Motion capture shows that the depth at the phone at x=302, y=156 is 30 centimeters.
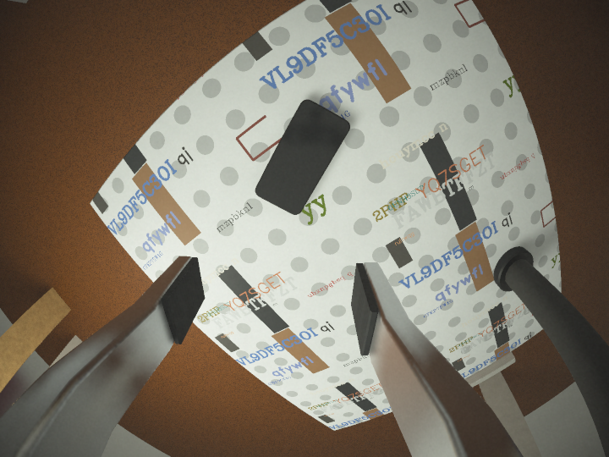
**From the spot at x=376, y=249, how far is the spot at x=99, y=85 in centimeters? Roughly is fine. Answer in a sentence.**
The vector from the spot at x=376, y=249 to the spot at x=99, y=85 has a length of 135 centimeters.

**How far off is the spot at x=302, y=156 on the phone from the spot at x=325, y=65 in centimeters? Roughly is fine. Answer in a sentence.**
A string stretched from the spot at x=302, y=156 on the phone to the spot at x=325, y=65 would measure 11 centimeters.

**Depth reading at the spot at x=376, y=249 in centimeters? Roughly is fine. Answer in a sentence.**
The range from the camera to the spot at x=376, y=249 is 35 centimeters.

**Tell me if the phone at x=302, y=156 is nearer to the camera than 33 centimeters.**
yes

